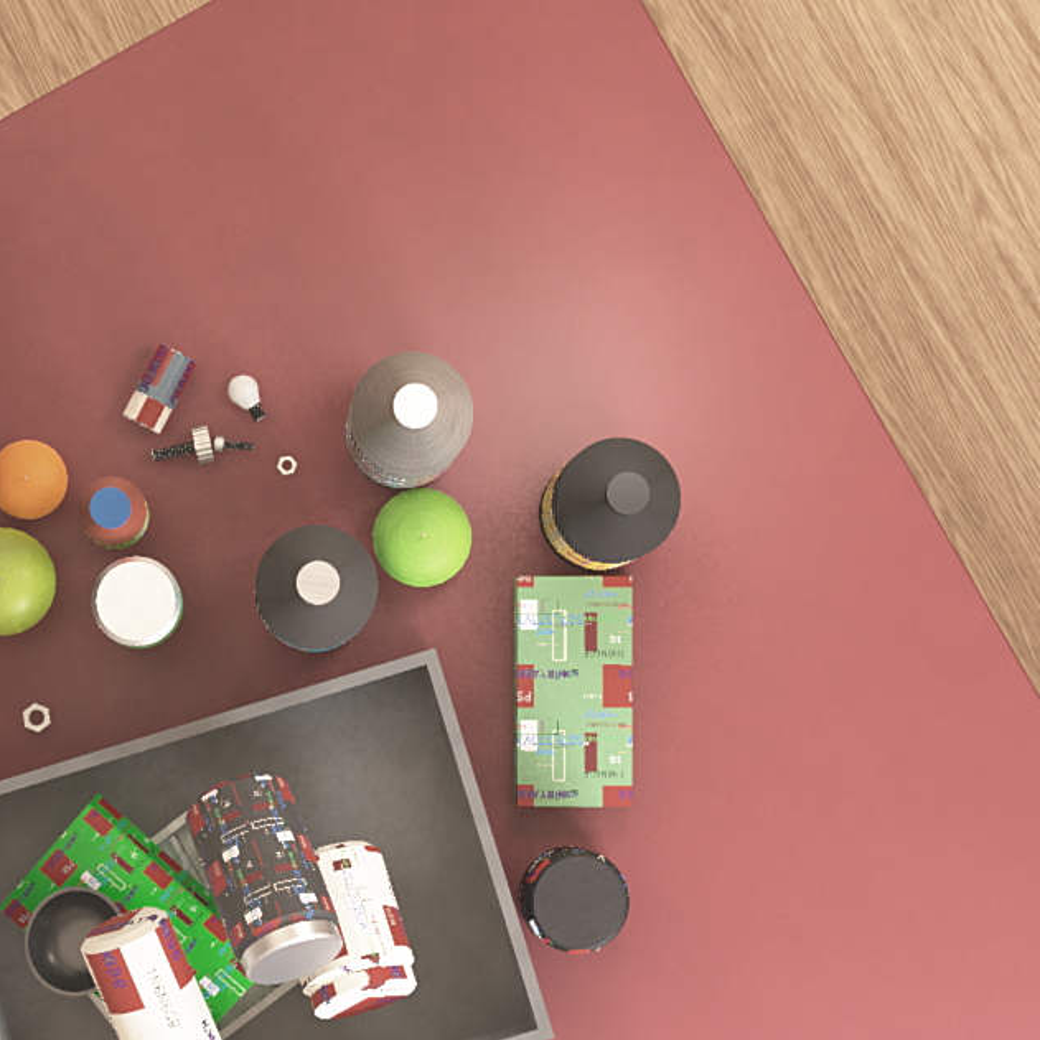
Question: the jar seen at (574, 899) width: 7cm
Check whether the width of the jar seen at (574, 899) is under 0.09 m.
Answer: Yes.

